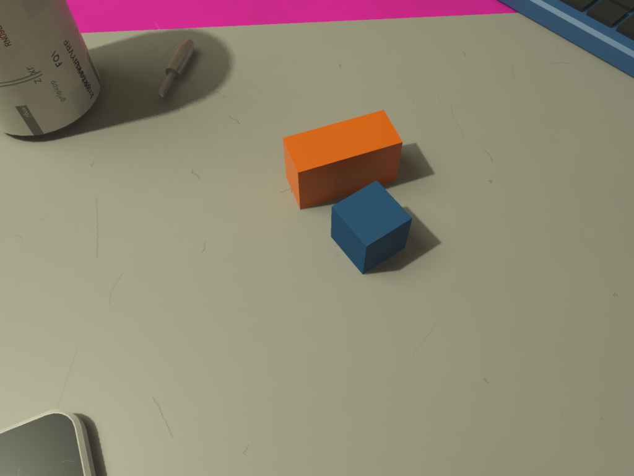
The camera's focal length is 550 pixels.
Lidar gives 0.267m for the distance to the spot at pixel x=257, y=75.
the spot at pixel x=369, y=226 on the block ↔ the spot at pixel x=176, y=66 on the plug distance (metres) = 0.132
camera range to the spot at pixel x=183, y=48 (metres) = 0.267
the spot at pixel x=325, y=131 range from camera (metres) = 0.215
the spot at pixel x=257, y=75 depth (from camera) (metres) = 0.267
